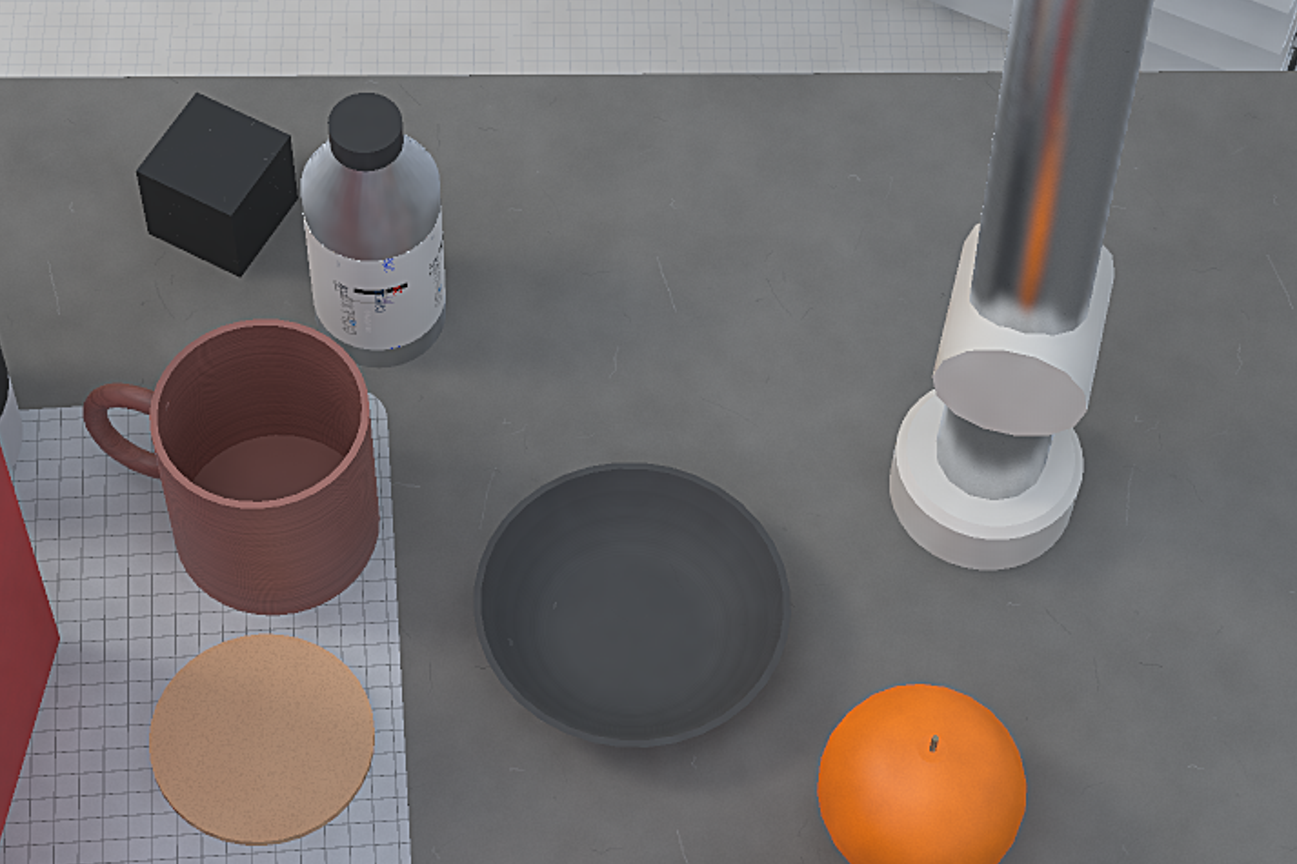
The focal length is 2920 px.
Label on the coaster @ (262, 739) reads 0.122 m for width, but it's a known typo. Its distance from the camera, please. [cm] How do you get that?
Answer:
Physical size ≈ 9.0 cm
Edges: (150, 740), (373, 740)
Apparent size = 373 − 150 = 223 px
Depth = focal length × physical size ÷ apparent size = 2920 × 9.0 ÷ 223 = 117.8 cm
